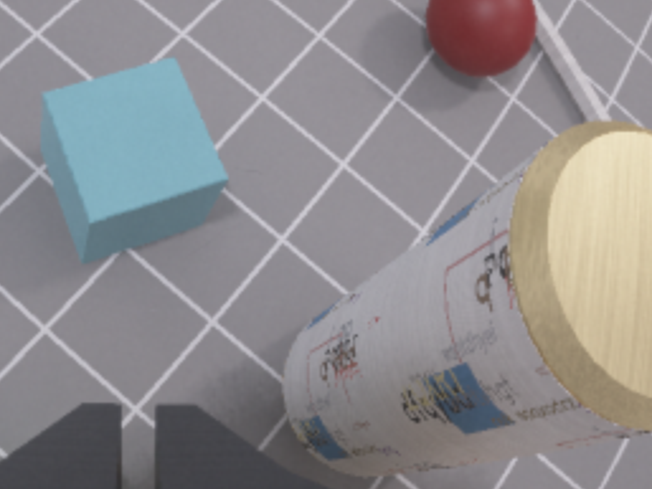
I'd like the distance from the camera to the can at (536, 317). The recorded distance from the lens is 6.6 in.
The depth is 6.6 in.
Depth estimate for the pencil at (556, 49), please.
The camera is 16.5 in from the pencil at (556, 49).
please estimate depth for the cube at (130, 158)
The camera is 11.2 in from the cube at (130, 158).
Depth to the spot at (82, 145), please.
The camera is 11 in from the spot at (82, 145).
